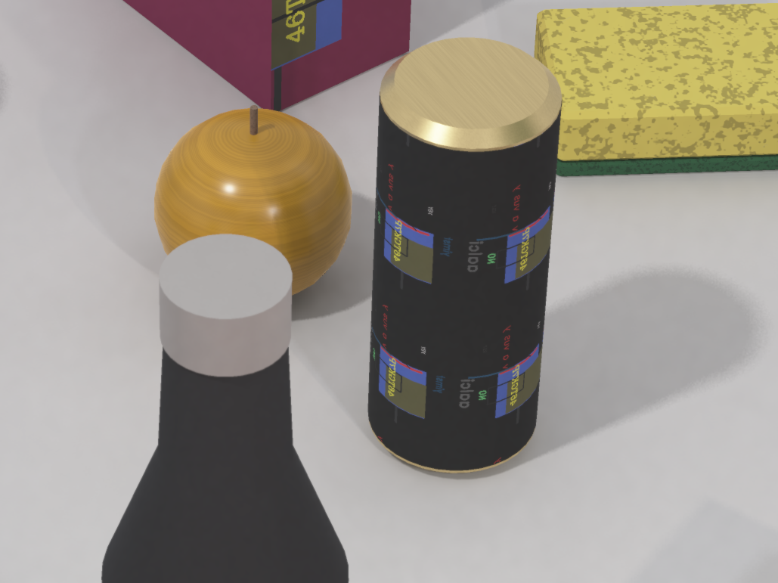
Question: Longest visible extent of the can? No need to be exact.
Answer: 14 centimeters

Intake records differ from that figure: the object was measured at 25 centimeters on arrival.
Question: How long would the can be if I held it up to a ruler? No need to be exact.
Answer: 25 centimeters

